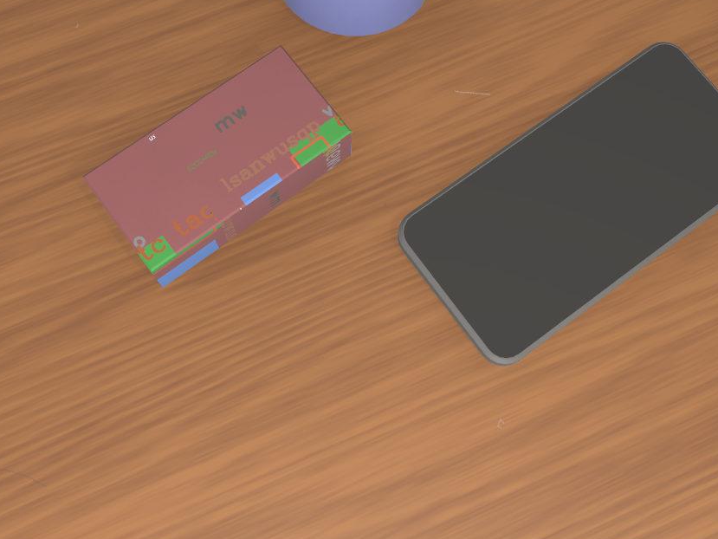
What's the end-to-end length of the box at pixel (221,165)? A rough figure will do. Looks like 9 centimetres.
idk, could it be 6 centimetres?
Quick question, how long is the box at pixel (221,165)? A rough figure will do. 9 centimetres.
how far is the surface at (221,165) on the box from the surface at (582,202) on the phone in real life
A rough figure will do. Around 14 centimetres, point to point.
